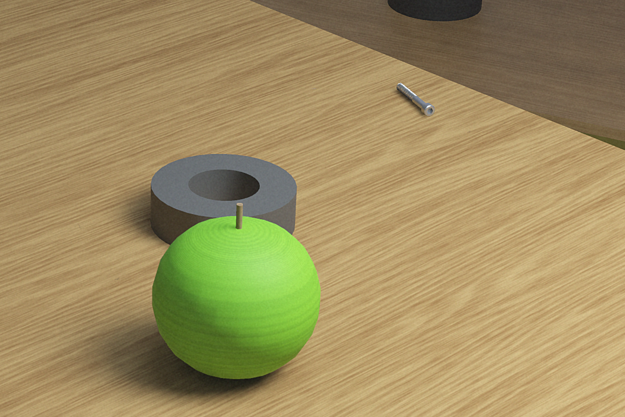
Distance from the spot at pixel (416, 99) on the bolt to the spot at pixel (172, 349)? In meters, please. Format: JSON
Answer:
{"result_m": 0.298}
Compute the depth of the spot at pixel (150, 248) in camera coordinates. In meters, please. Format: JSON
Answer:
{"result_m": 0.903}
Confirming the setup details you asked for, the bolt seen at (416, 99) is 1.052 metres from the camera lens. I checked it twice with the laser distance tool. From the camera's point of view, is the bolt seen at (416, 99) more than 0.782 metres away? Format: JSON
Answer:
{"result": true}
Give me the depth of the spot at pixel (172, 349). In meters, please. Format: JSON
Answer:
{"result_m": 0.797}
